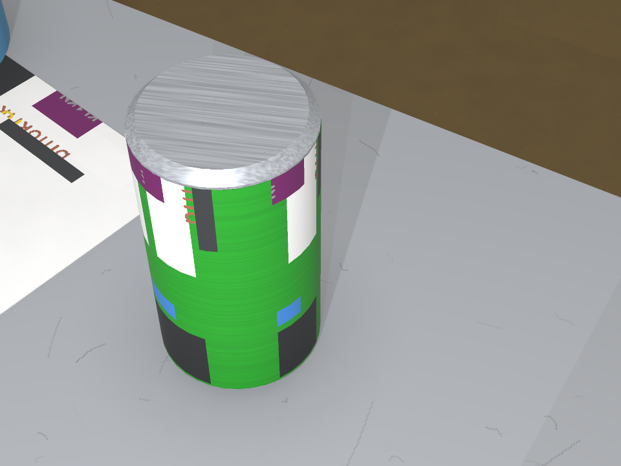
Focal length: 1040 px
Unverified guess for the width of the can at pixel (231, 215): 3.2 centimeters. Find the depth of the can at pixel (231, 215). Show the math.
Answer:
Real size ≈ 6.3 cm
Edge pixels: (141, 222), (320, 222)
Size in pixels = 320 − 141 = 179 px
Distance from the camera = focal length × real size ÷ size in pixels = 1040 × 6.3 ÷ 179 = 36.6 cm
